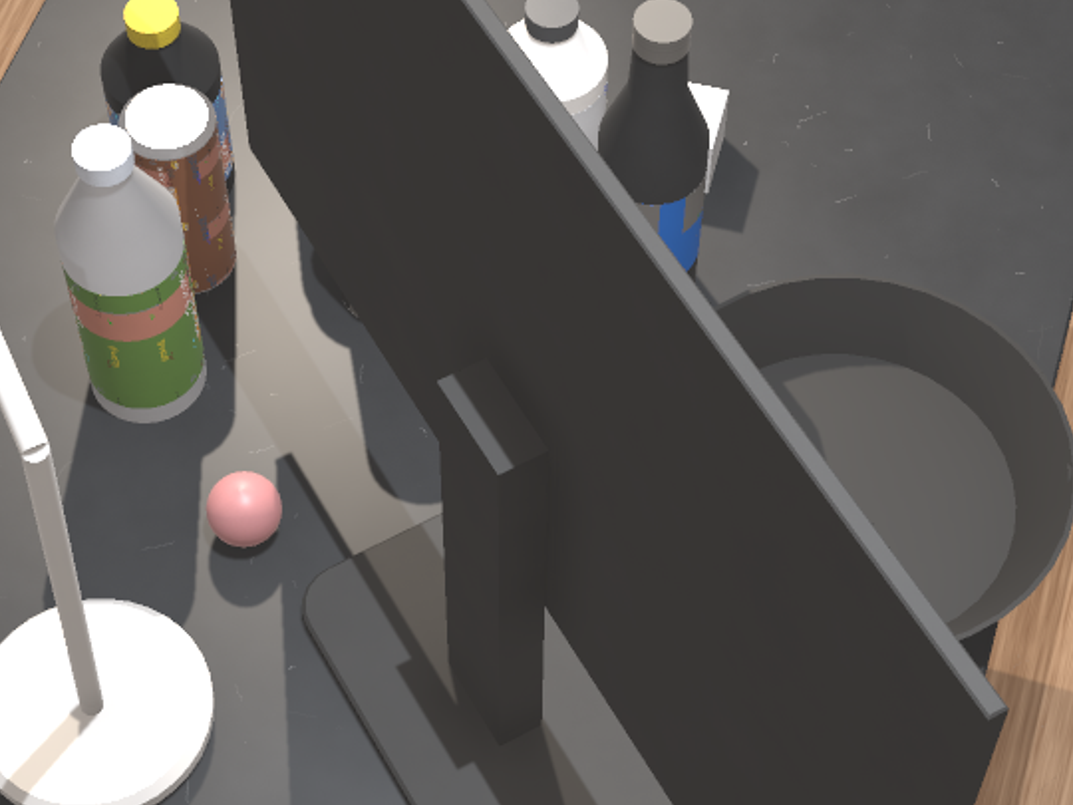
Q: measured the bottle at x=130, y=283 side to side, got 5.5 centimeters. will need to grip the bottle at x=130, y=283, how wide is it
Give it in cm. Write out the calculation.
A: Real size = 5.5 cm (from the question)
So the width is 5.5 cm.
